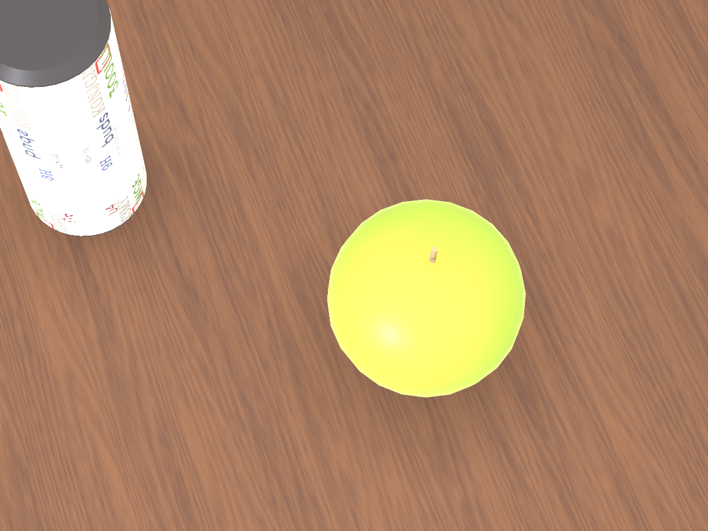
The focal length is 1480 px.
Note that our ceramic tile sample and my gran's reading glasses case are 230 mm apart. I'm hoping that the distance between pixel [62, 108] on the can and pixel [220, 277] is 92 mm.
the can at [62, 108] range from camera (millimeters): 549
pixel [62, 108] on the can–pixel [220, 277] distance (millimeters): 126
